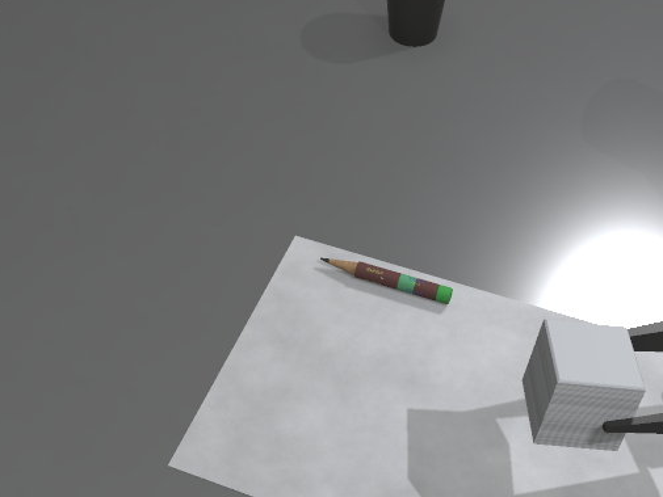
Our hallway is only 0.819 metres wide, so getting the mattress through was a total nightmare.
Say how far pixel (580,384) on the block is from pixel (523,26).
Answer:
0.663 metres.
